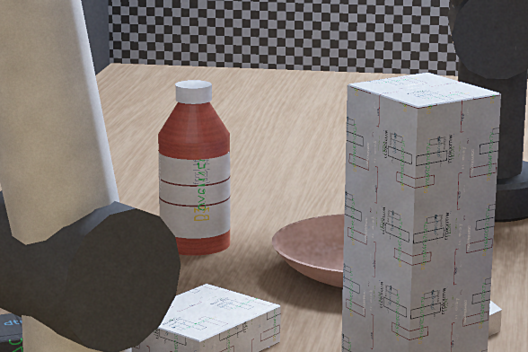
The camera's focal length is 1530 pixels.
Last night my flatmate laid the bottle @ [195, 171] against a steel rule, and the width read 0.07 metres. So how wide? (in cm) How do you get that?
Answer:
Real size ≈ 7.0 cm, as given
So the width is 7.0 cm.
